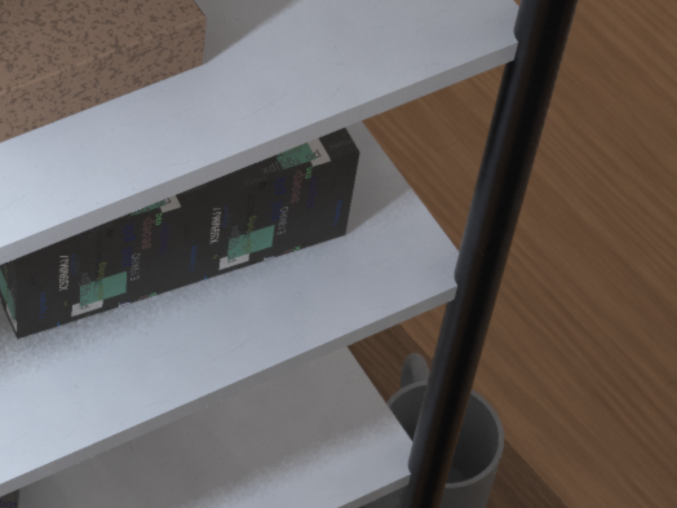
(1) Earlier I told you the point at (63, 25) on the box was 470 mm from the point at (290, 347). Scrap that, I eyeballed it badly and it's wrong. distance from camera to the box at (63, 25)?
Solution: Relative to the camera, the box at (63, 25) sits at a depth of 828 mm.
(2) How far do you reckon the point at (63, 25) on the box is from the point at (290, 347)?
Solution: A straight line from the point at (63, 25) on the box to the point at (290, 347) would be 218 mm long.
